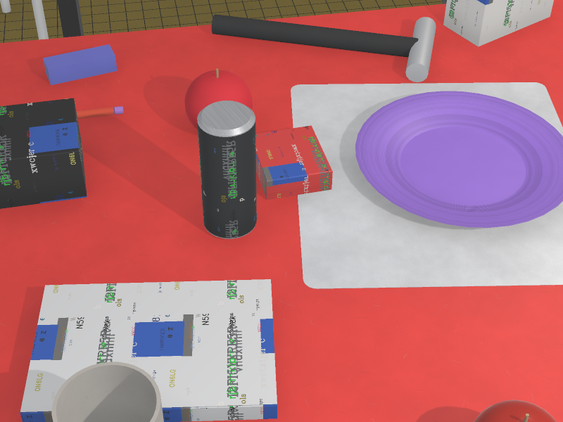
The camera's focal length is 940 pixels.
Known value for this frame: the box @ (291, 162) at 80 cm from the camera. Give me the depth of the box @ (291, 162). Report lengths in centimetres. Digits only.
80
